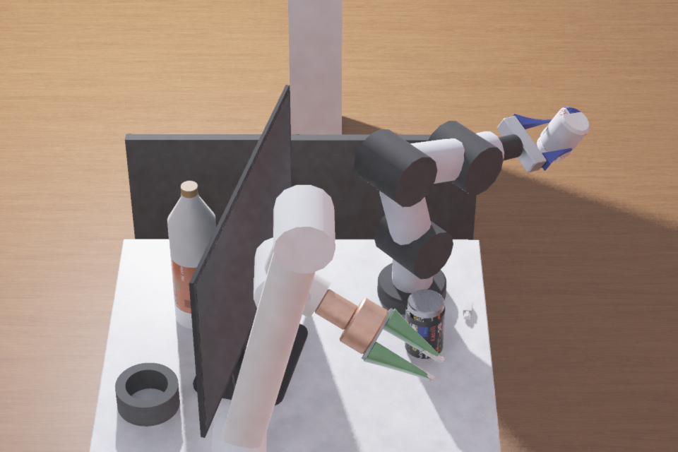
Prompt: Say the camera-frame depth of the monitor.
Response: ~9 feet.

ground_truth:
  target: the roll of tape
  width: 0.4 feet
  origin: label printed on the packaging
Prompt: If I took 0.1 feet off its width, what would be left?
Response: 0.3 feet.

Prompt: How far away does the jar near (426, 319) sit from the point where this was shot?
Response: ~10.5 feet.

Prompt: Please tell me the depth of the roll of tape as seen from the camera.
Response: ~10.2 feet.

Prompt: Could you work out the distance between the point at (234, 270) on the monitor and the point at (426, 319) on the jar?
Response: ~1.4 feet.

